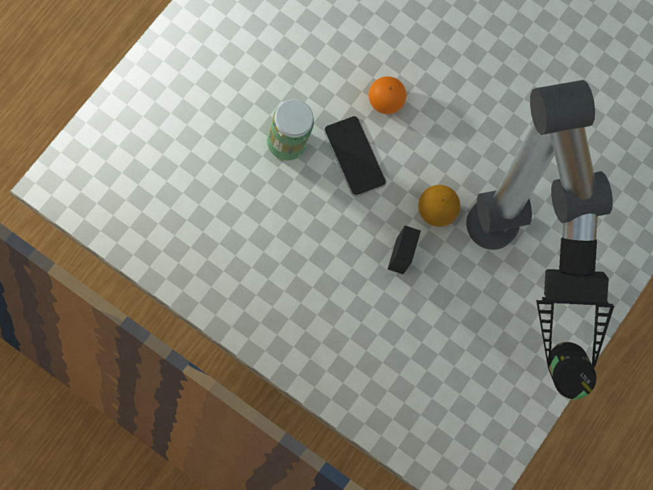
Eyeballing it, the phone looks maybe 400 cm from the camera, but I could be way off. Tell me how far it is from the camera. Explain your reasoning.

Actual span ≈ 7.2 cm
Endpoints: (338, 163), (372, 148)
Span in pixels = sqrt((372 - 338)^2 + (163 - 148)^2) = 37 px
Focal length ≈ 1600 px
Distance = focal length * actual span / span in pixels = 1600 * 7.2 / 37 = 311.4 cm
